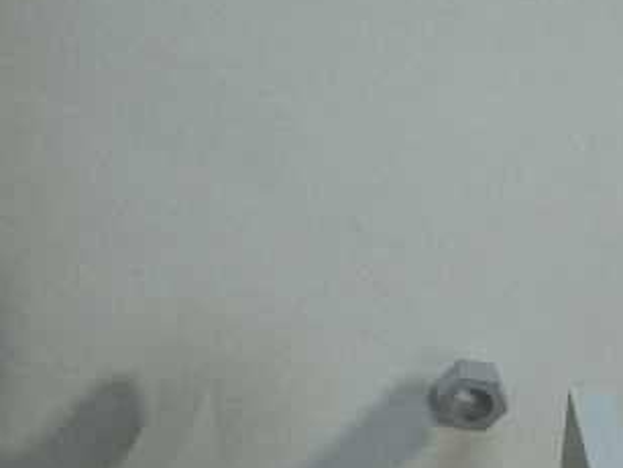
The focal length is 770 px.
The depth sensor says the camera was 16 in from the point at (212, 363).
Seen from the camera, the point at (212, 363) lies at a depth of 16 in.
